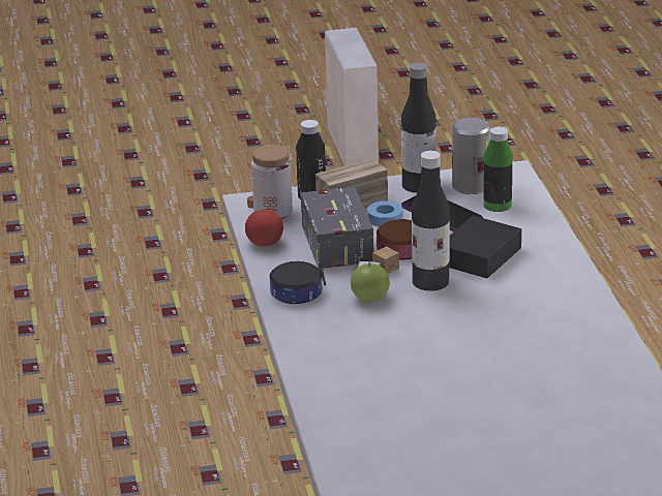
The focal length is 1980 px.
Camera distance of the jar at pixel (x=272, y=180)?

About 337 centimeters from the camera.

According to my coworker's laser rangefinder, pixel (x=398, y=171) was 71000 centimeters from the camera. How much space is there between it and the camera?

It looks closer to 500 centimeters, so I'd double-check that 71000 centimeters.

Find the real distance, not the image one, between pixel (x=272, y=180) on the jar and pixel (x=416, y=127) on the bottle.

About 27 centimeters.

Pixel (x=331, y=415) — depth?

It's 289 centimeters away.

